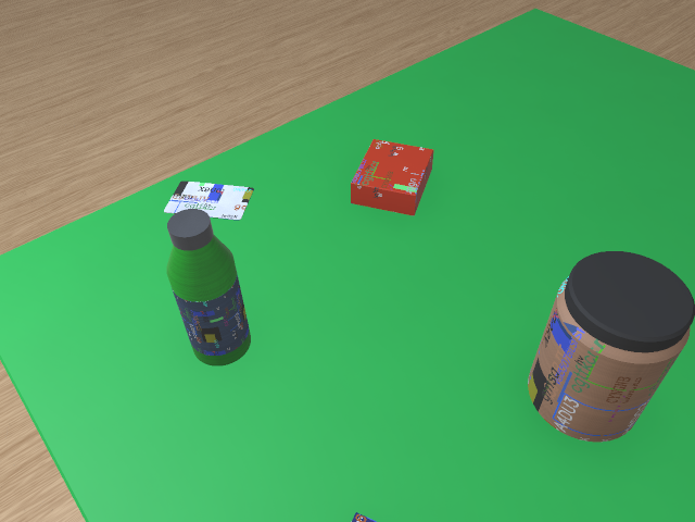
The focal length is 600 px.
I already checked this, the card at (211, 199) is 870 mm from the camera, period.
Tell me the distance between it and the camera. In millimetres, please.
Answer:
870
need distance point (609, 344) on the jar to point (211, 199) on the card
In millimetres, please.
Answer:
577
